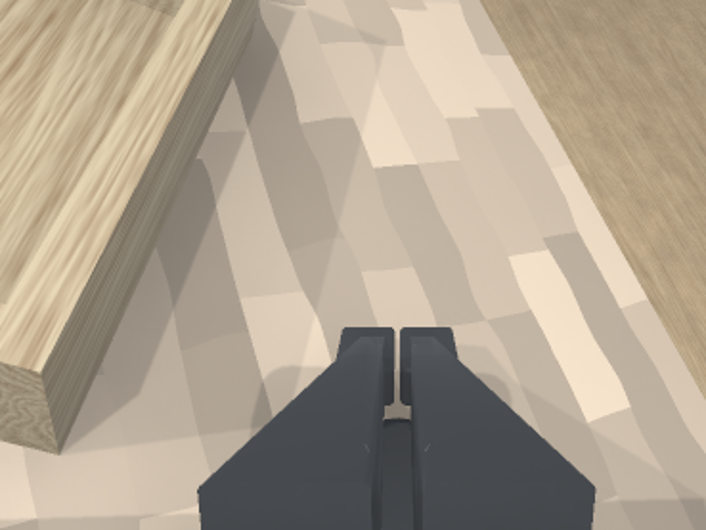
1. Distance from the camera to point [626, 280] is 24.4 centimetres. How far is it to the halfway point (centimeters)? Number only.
12.2
